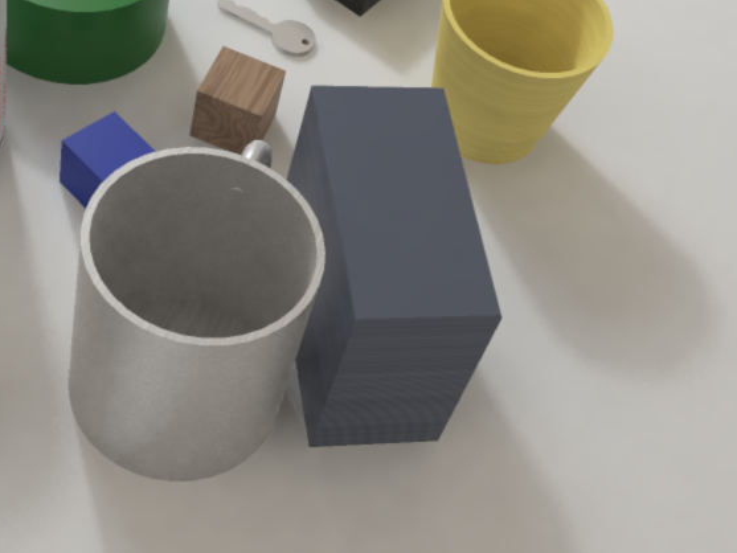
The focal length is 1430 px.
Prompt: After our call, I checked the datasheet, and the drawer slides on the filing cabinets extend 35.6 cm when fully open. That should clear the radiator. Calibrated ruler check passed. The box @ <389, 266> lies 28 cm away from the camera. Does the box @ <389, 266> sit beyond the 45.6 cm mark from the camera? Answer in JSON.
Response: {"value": false}

